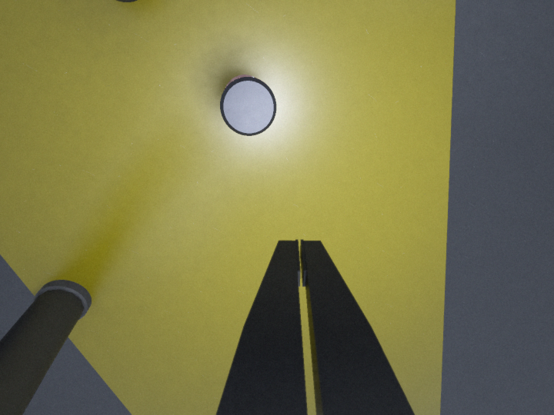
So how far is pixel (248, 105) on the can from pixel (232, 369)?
About 12 inches.
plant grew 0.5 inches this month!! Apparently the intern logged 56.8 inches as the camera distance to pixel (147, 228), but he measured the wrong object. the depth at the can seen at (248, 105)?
About 13.3 inches.
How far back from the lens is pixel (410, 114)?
About 19.3 inches.
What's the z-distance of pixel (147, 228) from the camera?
About 20.4 inches.
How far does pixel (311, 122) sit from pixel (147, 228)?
About 13.3 inches.
